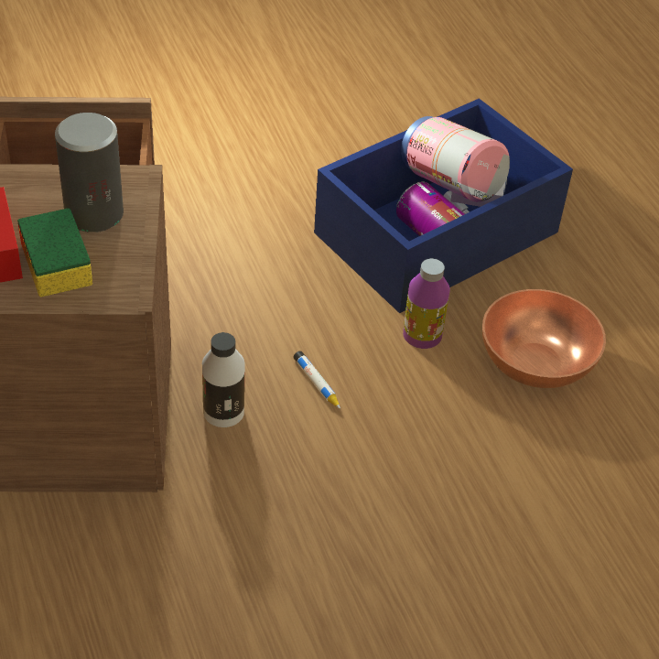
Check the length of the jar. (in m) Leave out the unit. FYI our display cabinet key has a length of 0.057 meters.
0.16

